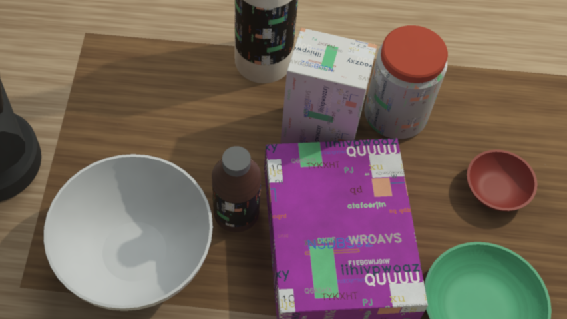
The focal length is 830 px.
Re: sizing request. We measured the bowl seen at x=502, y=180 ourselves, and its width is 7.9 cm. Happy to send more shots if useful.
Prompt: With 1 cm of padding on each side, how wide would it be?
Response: That would be 9.9 cm.

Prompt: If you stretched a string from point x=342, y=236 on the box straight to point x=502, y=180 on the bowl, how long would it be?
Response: It comes to 23.3 cm.

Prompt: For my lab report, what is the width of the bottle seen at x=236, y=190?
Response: 5.1 cm

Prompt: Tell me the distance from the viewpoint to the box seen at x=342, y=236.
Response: The depth is 90.9 cm.

